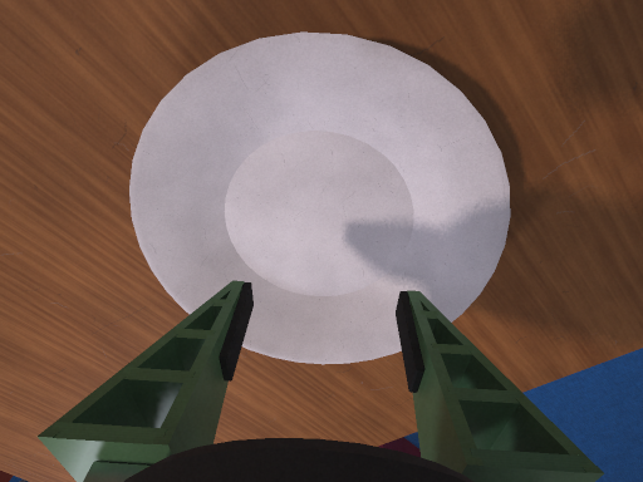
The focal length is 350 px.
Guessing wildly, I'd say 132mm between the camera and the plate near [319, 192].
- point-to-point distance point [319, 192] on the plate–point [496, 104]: 79mm
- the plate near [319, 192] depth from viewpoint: 156mm
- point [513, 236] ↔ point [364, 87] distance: 104mm
